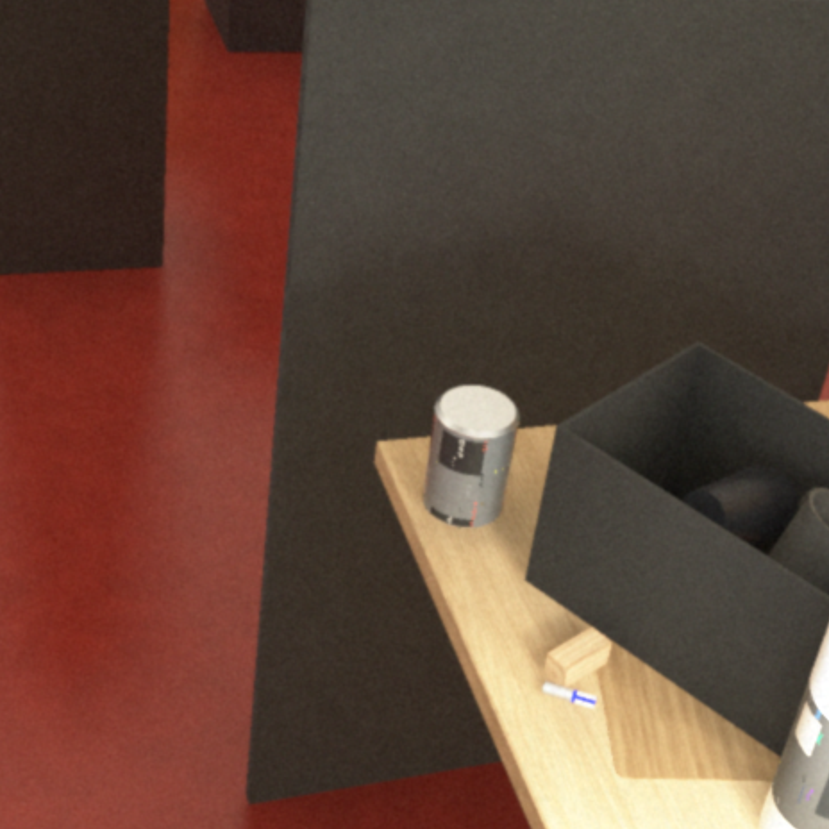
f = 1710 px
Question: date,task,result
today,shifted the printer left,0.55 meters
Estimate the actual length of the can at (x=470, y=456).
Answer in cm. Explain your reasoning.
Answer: Distance from the camera ≈ 151.0 cm
Endpoints: (458, 525), (481, 386)
Size in the image = √((481 - 458)² + (525 - 386)²) = 141 px
Real size = distance from the camera × size in the image / focal length = 151.0 × 141 / 1710 = 12.5 cm
